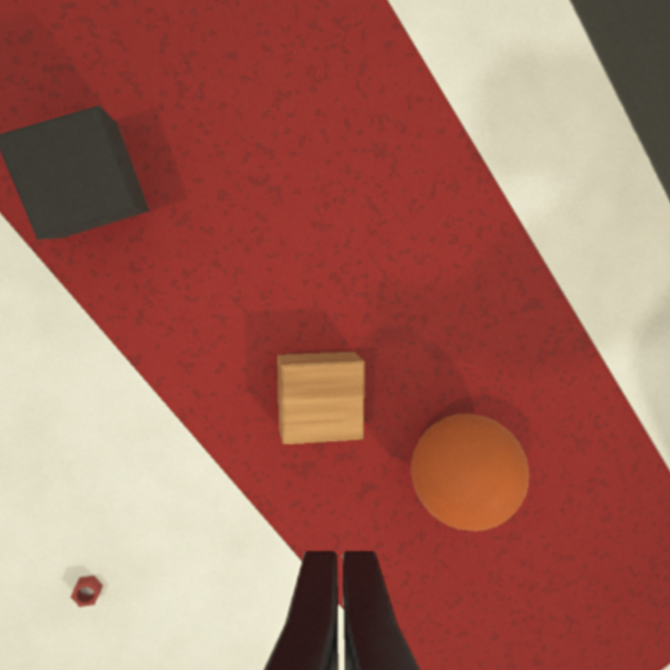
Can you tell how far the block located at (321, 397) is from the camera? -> Seen from the camera, the block located at (321, 397) lies at a depth of 27.2cm.
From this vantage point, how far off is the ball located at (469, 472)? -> Relative to the camera, the ball located at (469, 472) sits at a depth of 26.1cm.
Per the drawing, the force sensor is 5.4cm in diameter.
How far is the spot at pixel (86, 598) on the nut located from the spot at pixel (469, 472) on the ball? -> The straight-line distance between the spot at pixel (86, 598) on the nut and the spot at pixel (469, 472) on the ball is 20.4cm.
